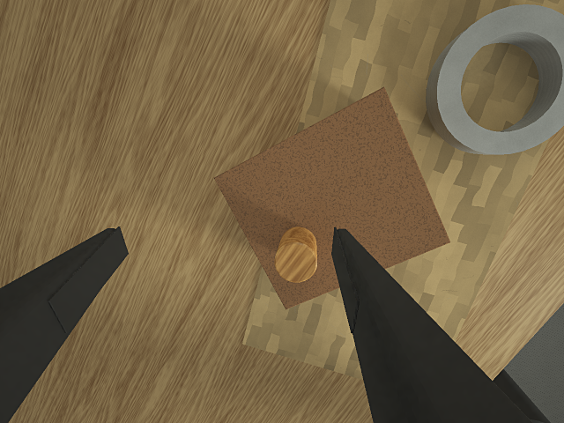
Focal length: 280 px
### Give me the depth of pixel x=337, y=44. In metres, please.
roughly 0.258 m

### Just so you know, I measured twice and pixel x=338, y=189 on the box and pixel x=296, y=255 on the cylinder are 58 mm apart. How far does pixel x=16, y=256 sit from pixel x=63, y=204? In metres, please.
roughly 0.099 m

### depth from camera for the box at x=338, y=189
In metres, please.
roughly 0.198 m

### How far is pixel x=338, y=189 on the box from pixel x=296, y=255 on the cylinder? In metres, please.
0.058 m

